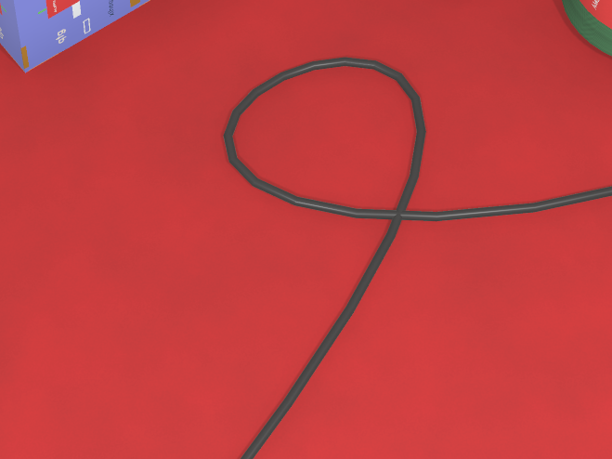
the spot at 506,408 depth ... 650 mm
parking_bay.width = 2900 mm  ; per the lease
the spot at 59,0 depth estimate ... 695 mm
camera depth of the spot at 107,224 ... 681 mm
